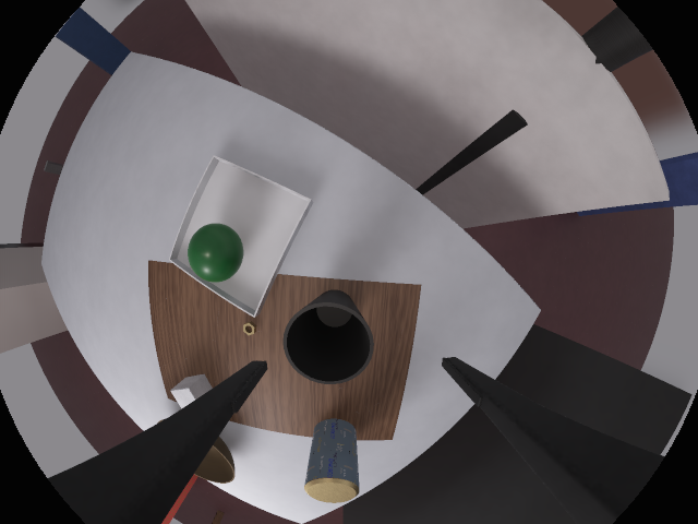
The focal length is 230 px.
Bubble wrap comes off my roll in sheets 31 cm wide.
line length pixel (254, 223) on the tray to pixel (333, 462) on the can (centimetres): 31.2
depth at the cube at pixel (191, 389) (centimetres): 24.4
